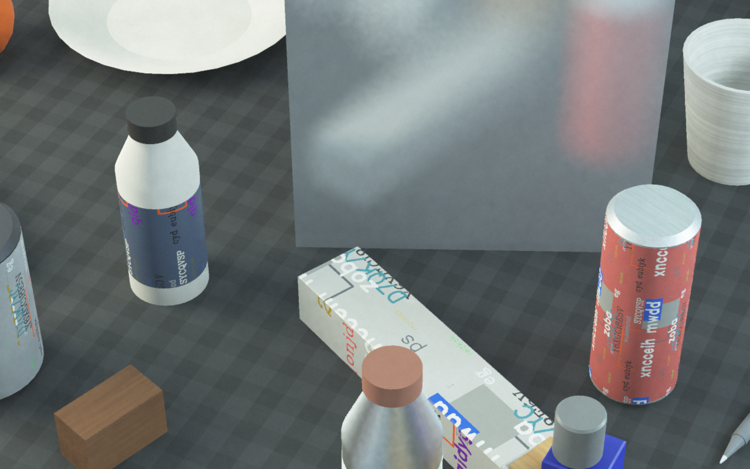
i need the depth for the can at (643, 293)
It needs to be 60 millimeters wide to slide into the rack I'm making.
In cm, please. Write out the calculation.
Actual span: about 5.2 cm
Edges: (598, 288), (688, 301)
Span in the image = sqrt((688 - 598)^2 + (301 - 288)^2) = 91 px
Focal length: about 1760 px
Distance = focal length * actual span / span in the image = 1760 * 5.2 / 91 = 100.6 cm
